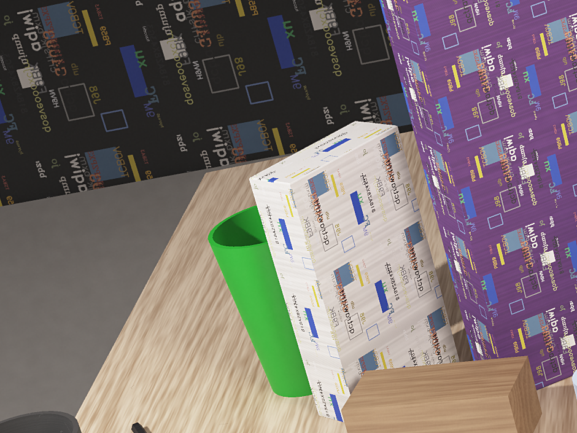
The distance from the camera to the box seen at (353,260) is 1.2 metres.
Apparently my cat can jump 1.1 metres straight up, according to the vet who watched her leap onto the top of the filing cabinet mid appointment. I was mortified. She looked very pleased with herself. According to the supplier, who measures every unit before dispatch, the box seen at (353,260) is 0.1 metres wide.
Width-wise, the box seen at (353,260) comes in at 0.1 metres.
